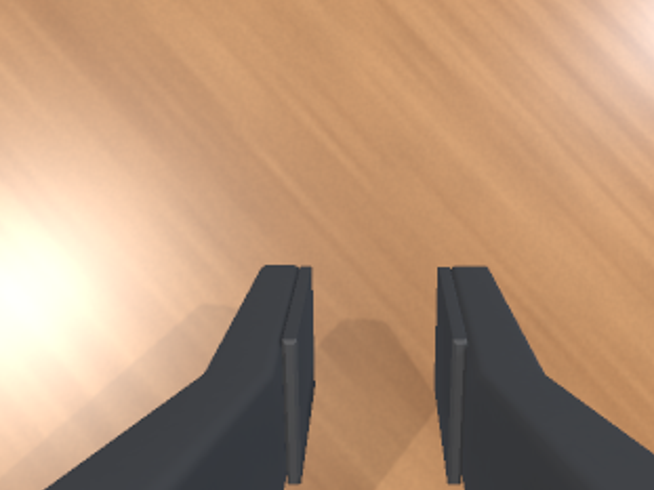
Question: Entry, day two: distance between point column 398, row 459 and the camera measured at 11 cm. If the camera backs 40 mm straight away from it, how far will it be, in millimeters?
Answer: 150 mm

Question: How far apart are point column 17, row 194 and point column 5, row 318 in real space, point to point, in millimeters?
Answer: 18 mm

